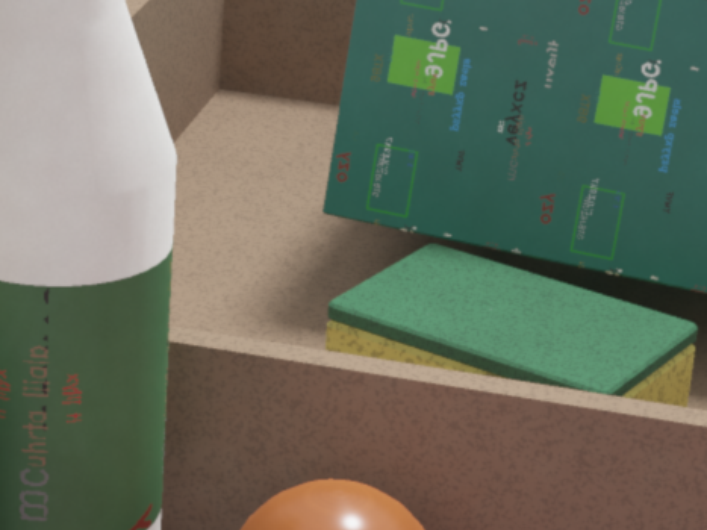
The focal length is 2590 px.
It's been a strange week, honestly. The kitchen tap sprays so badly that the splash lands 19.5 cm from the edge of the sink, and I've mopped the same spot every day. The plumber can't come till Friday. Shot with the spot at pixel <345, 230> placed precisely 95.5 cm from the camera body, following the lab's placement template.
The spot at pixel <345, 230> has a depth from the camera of 95.5 cm.
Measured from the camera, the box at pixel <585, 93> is 83.5 cm away.
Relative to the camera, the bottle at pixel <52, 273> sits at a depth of 62 cm.
